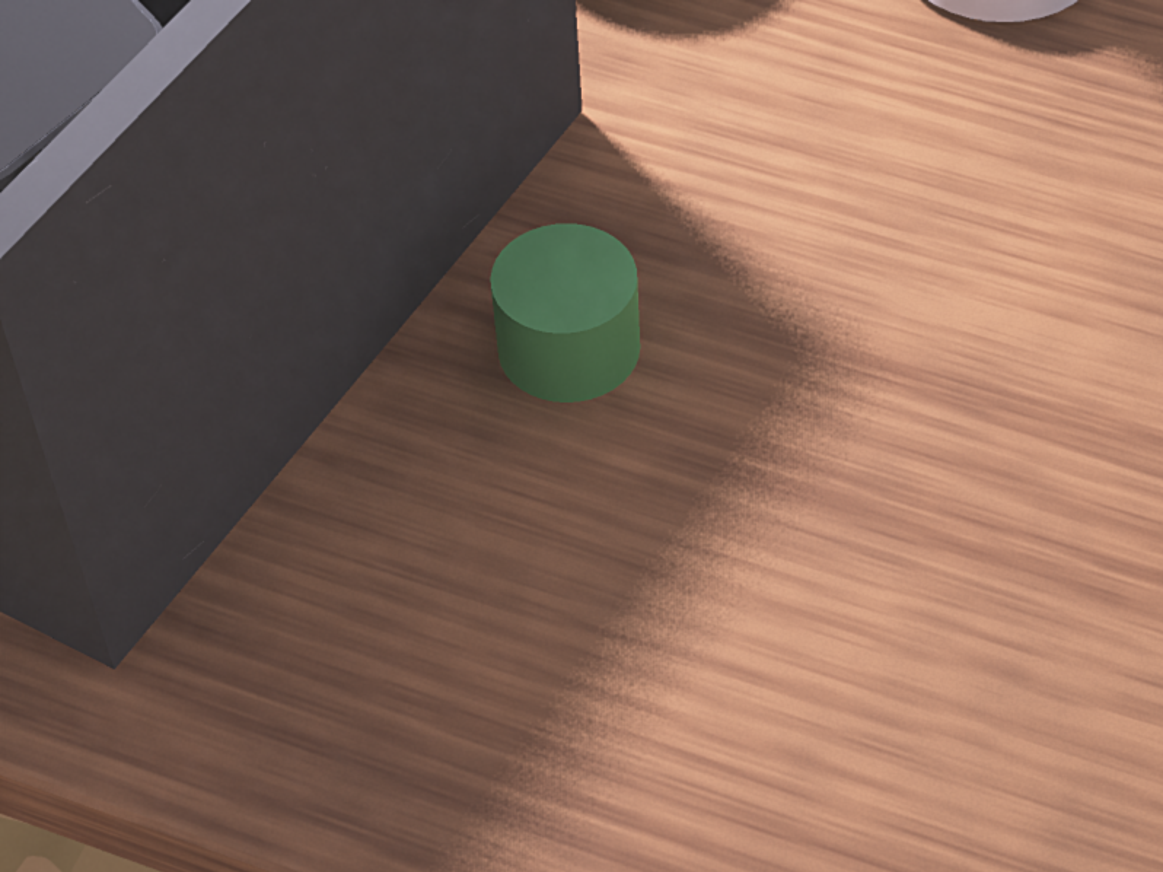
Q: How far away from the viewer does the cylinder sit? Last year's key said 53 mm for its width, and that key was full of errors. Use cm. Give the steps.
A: Physical size ≈ 4.3 cm
Endpoints: (494, 316), (636, 309)
Apparent size = √((636 − 494)² + (316 − 309)²) = 142 px
Focal length ≈ 2770 px
Distance from the camera = focal length × physical size / apparent size = 2770 × 4.3 / 142 = 83.9 cm
